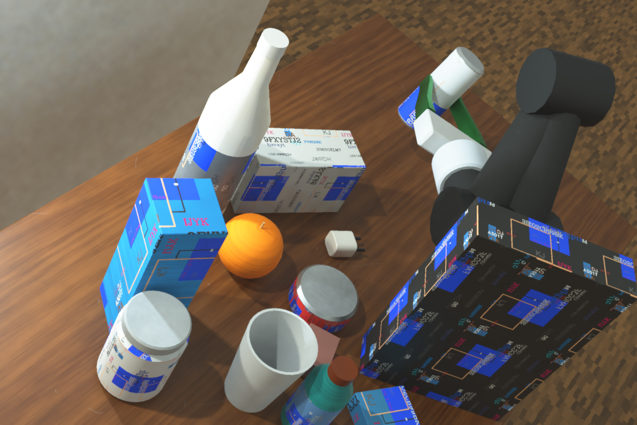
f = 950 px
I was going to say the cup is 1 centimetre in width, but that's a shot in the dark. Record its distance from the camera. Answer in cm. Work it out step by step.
Actual span ≈ 7.5 cm
Edge pixels: (243, 334), (289, 386)
Span in the image = √((289 - 243)² + (386 - 334)²) = 69 px
Distance = focal length × actual span / span in the image = 950 × 7.5 / 69 = 103.3 cm
